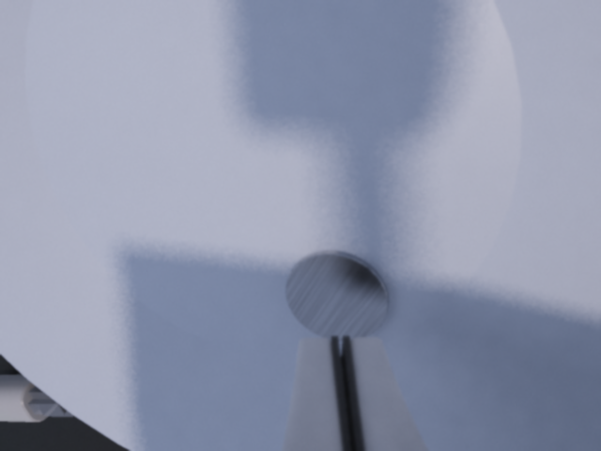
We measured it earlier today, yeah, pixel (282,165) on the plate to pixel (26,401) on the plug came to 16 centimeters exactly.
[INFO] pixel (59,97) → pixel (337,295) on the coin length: 10.1 centimeters.
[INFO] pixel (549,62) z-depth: 8.9 centimeters.
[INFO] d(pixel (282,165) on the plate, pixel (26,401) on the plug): 16 centimeters.
